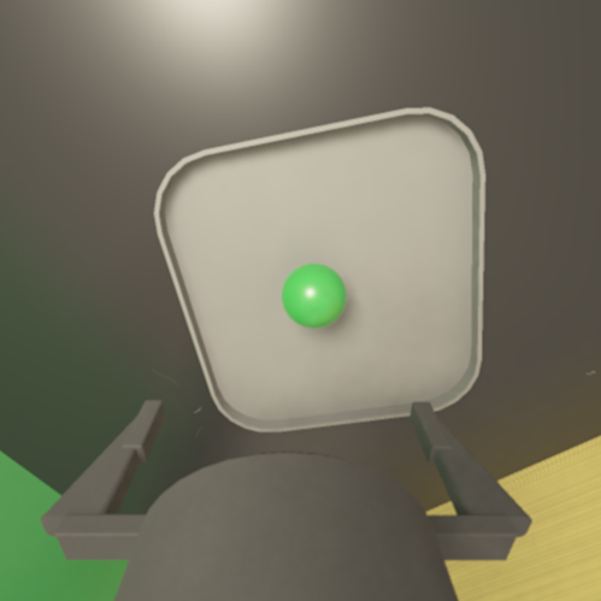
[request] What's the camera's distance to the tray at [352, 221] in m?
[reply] 0.221
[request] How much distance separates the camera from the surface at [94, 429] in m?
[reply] 0.294
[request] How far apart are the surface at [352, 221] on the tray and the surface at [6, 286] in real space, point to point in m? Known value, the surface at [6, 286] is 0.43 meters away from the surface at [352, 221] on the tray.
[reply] 0.43
